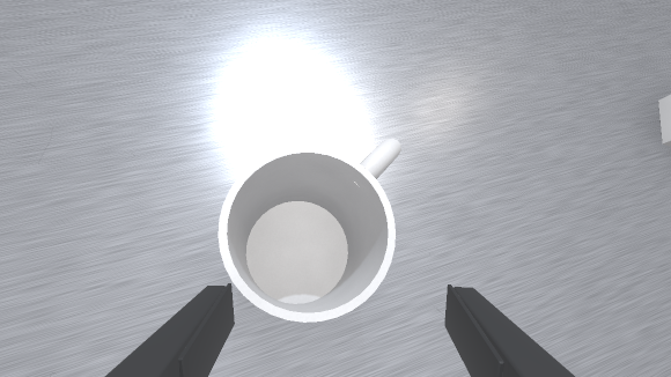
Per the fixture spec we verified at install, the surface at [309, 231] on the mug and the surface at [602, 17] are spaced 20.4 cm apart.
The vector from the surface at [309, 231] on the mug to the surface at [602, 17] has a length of 20.4 cm.
